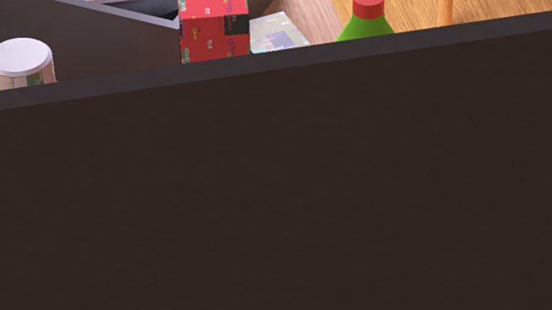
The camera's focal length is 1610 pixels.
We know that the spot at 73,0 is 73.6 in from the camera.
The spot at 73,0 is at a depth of 73.6 in.
